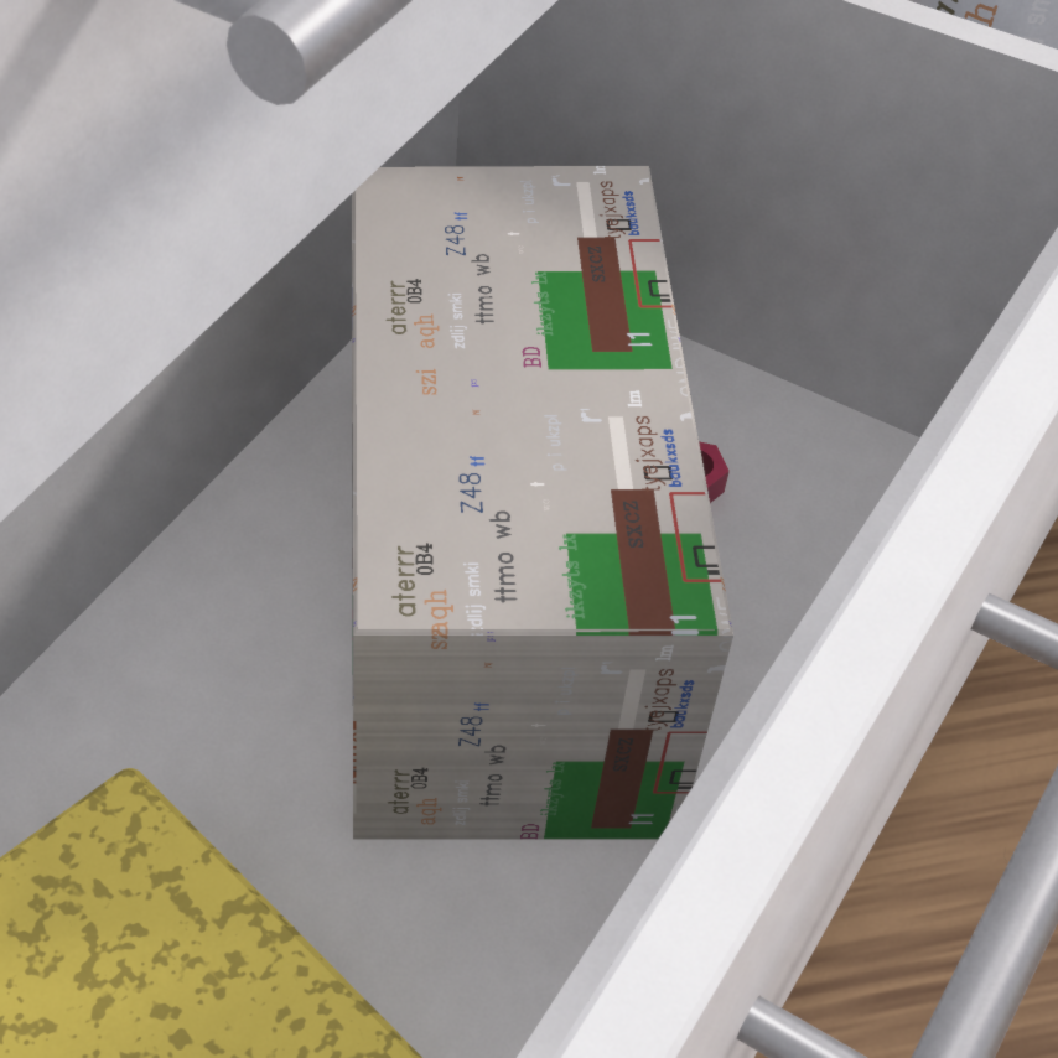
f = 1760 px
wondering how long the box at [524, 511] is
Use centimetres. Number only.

15.9

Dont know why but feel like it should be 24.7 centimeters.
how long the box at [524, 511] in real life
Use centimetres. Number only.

15.9

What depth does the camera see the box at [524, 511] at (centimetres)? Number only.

35.2

